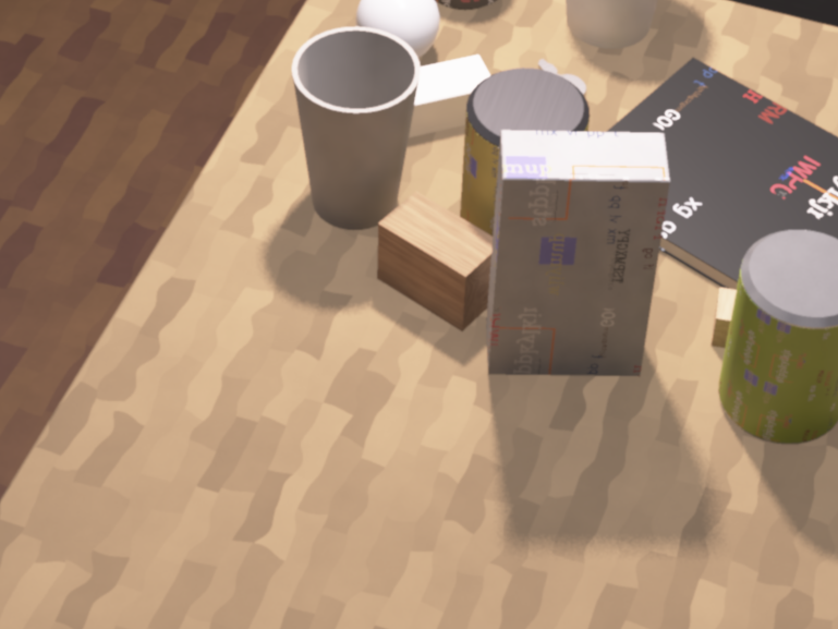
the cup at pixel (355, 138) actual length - 12.7 cm.
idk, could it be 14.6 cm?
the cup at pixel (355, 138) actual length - 12.7 cm.
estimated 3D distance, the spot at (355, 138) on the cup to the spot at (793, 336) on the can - 29 cm.
